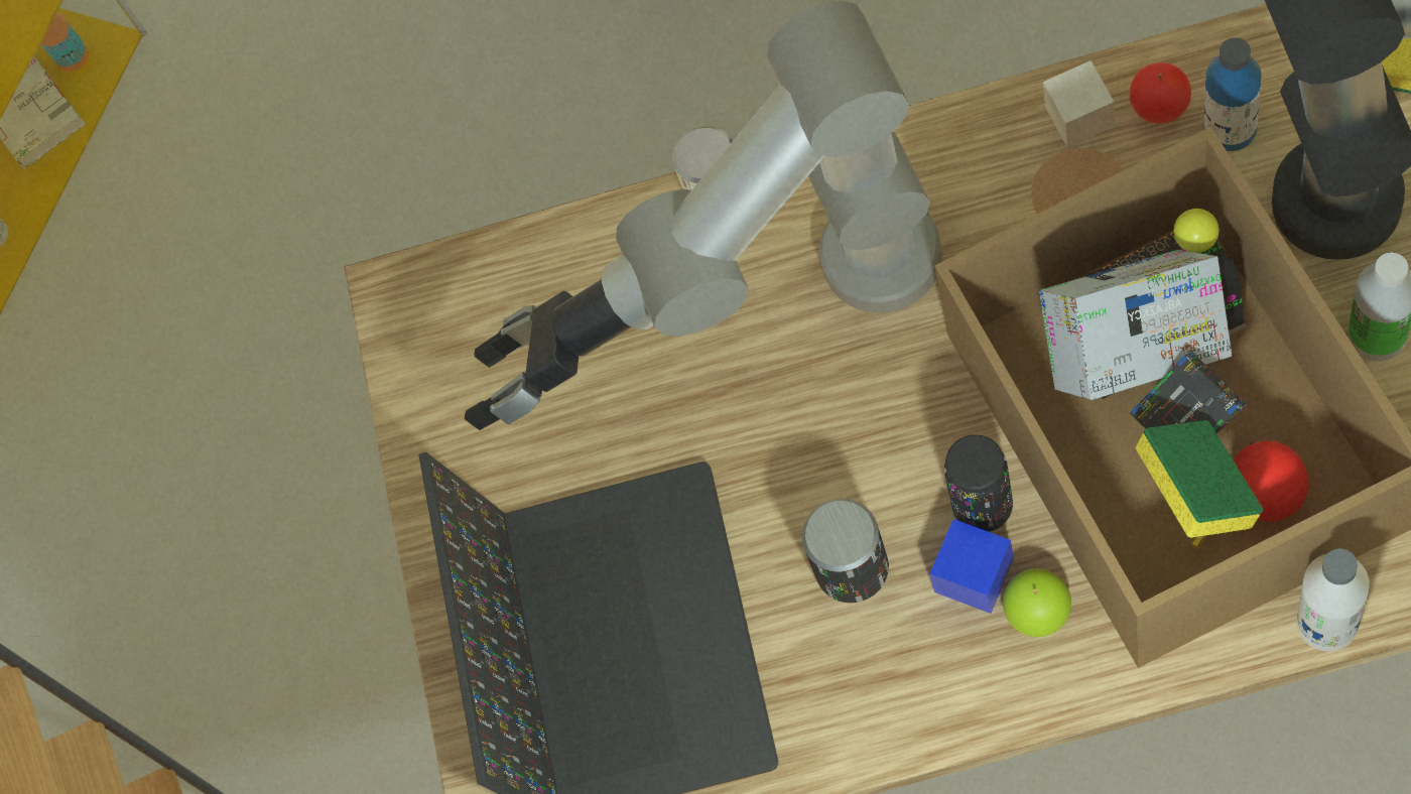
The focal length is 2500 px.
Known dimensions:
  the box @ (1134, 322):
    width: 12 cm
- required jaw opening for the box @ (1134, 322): 12 cm
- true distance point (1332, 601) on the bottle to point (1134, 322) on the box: 34 cm
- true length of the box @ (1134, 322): 19 cm
